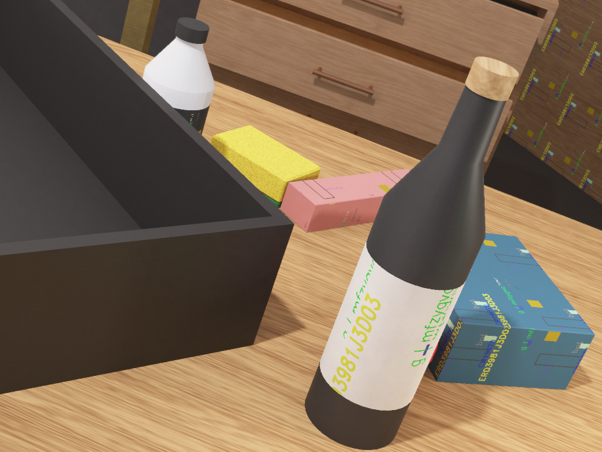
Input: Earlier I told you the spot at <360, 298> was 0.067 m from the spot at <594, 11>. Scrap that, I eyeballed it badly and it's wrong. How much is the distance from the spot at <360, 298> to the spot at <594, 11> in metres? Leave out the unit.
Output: 3.101
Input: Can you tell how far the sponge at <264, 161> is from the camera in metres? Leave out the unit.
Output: 1.072
